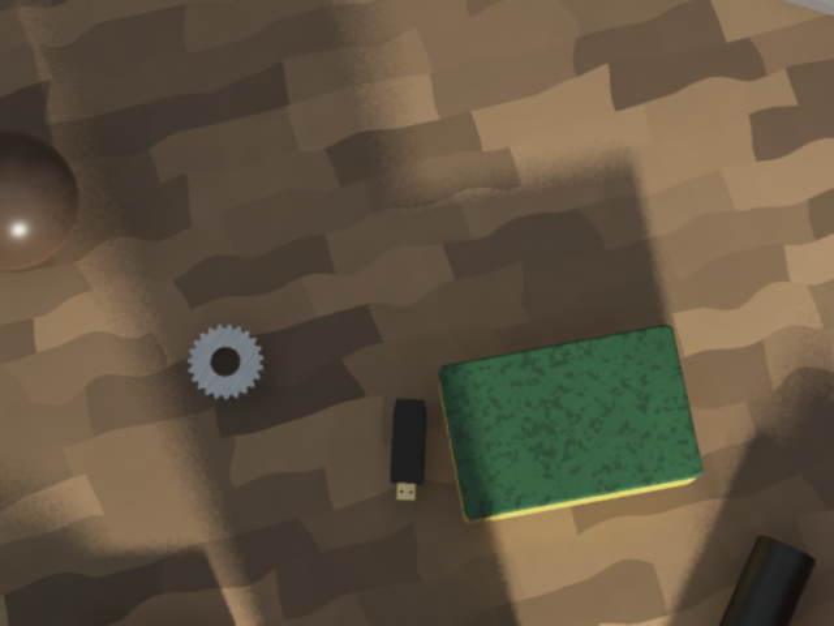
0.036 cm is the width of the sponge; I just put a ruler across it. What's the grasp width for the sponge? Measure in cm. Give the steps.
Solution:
0.036 cm can't be right, so I'll go by the picture.
Depth: about 70.9 cm
Endpoints: (555, 344), (584, 503)
Size in the image = sqrt((584 - 555)^2 + (503 - 344)^2) = 162 px
Focal length: about 1800 px
Real size = depth * size in the image / focal length = 70.9 * 162 / 1800 = 6.4 cm
